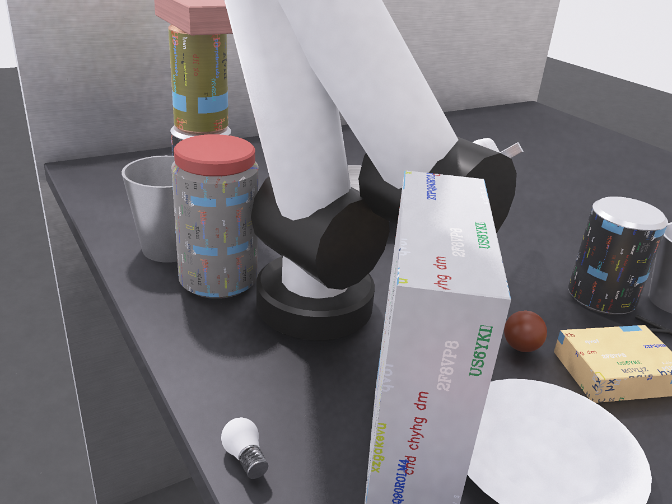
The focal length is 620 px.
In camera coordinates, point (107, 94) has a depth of 92.3 centimetres.
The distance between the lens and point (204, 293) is 63.9 centimetres.
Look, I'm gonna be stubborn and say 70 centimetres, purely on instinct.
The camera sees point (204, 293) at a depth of 63.9 centimetres.
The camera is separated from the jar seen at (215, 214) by 59.4 centimetres.
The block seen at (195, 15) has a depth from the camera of 65.5 centimetres.
